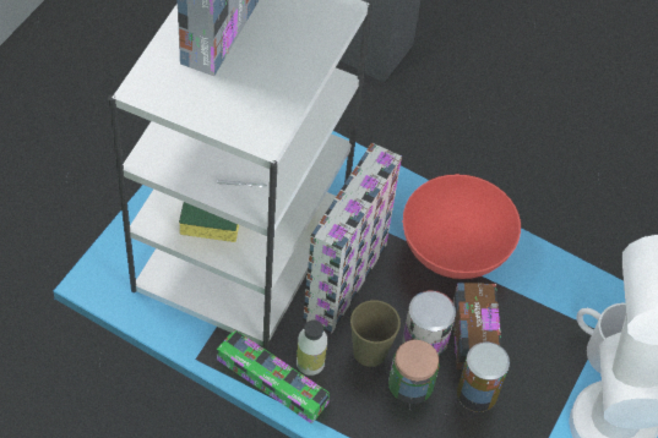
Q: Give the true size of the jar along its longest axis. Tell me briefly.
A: close to 0.1 meters
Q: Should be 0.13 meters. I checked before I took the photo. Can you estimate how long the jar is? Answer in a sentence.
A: I'll go with the given 0.13 meters.
